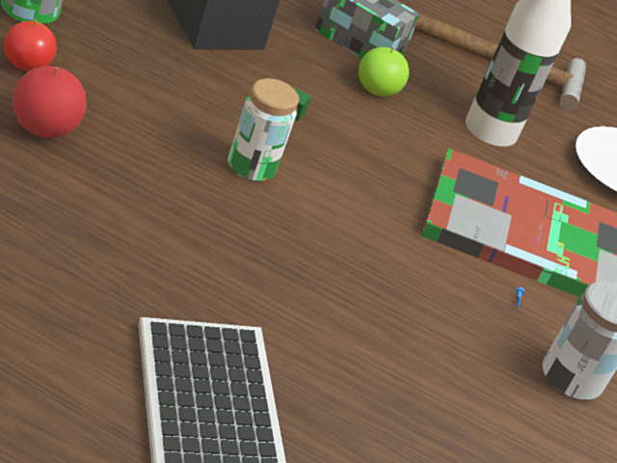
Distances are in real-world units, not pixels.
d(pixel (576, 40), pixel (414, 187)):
0.55 m
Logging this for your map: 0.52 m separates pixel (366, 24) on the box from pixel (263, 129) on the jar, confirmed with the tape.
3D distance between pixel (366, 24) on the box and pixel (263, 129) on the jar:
0.52 m
